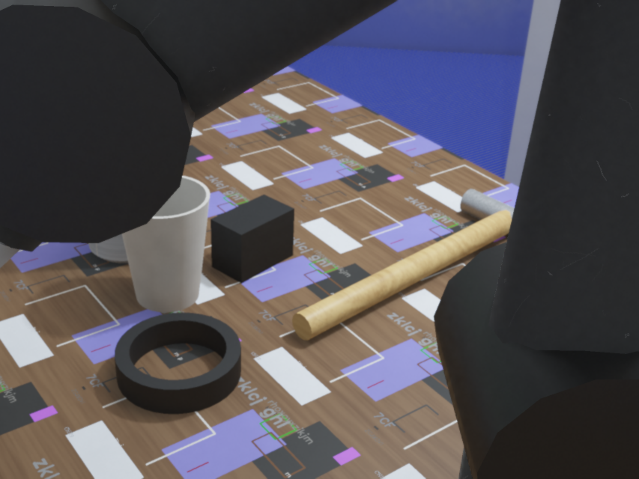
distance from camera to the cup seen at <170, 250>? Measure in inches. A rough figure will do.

about 29 inches

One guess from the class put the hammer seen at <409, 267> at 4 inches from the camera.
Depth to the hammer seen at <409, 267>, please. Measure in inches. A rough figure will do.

about 32 inches

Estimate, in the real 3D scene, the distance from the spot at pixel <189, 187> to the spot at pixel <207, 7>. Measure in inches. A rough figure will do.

about 18 inches

